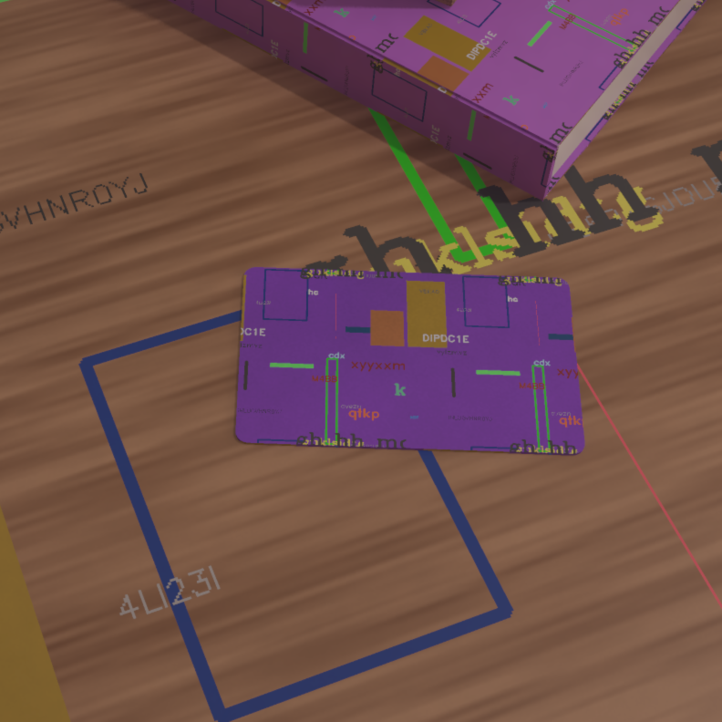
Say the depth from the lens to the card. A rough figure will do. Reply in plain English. About 16 in from the camera.
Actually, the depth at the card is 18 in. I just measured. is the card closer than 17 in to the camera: No
